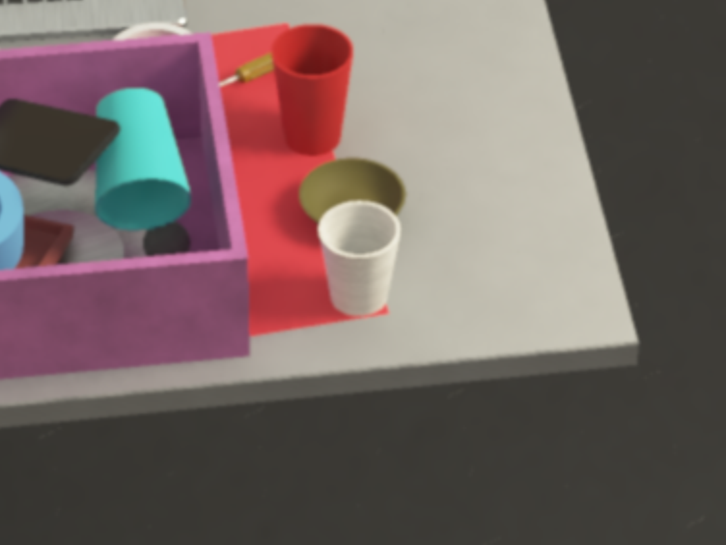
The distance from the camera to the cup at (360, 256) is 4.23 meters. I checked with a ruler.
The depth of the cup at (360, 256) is 4.23 meters.
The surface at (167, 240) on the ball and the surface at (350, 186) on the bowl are 0.26 meters apart.
